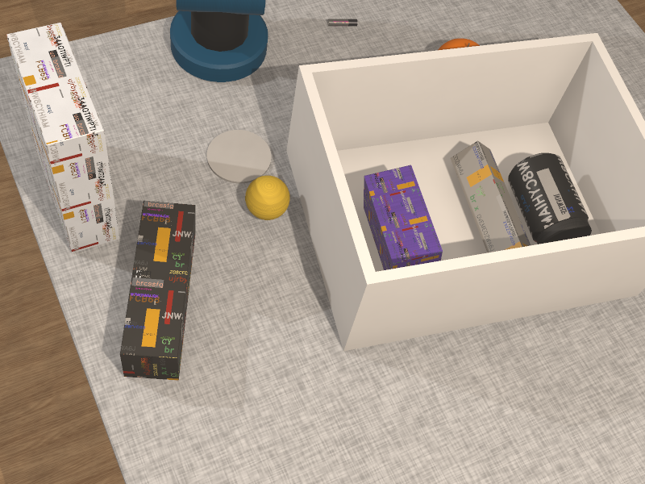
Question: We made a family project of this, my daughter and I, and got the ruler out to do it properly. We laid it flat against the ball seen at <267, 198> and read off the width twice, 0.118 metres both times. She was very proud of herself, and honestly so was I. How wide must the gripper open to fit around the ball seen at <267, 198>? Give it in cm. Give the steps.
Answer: Physical size ≈ 11.8 cm (as stated)
No estimate is needed, so the answer is 11.8 cm.
